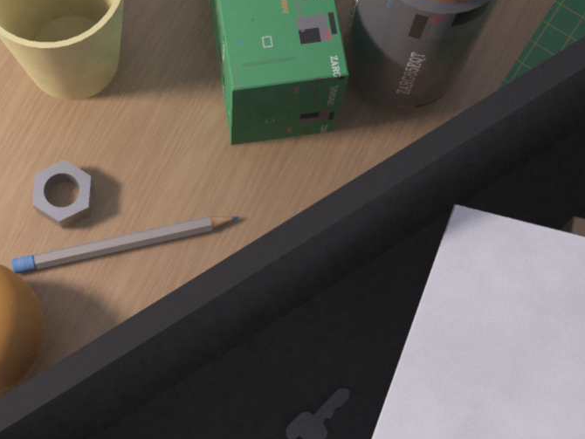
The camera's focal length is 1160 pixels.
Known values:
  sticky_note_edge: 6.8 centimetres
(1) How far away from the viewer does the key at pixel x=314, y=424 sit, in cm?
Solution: 64
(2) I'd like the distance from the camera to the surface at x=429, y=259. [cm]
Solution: 67.3
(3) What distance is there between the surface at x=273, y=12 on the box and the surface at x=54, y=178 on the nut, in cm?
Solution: 16
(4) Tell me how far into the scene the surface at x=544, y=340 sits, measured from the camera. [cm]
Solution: 49.6
